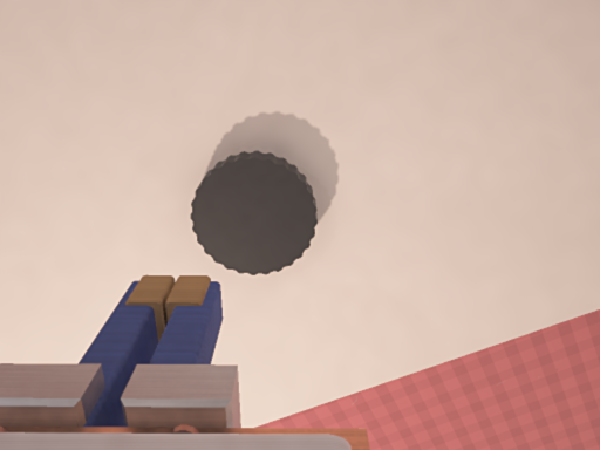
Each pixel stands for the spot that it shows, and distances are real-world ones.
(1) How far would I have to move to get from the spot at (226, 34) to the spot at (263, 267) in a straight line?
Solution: 97 mm
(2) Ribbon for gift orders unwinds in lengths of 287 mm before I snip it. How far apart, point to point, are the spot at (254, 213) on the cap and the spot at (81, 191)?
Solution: 78 mm
